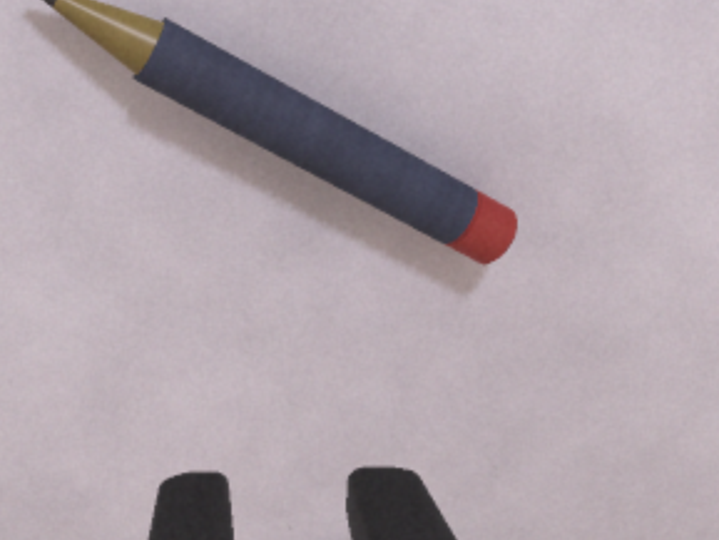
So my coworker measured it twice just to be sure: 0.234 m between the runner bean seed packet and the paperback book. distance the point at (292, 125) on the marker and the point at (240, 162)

0.02 m

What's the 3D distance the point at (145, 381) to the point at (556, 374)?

0.095 m

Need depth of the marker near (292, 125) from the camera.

0.194 m

